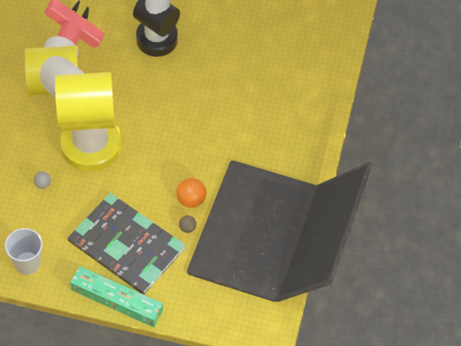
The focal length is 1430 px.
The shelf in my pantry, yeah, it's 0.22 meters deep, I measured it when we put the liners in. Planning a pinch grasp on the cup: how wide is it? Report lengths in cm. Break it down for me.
Depth ≈ 319.6 cm
Endpoints: (6, 251), (41, 251)
Size in pixels = 41 - 6 = 35 px
Actual size = depth · size in pixels / focal length = 319.6 · 35 / 1430 = 7.8 cm
